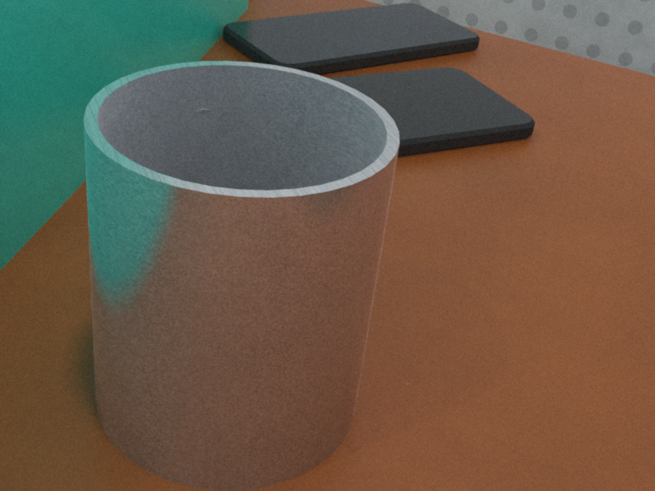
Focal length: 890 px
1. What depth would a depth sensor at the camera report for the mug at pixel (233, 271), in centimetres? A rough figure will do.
~19 cm
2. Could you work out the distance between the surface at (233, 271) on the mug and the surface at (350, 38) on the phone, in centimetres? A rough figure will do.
~34 cm
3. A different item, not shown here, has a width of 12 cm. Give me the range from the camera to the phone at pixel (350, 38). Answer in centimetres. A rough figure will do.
~51 cm
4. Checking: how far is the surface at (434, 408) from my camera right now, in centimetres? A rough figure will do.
~27 cm
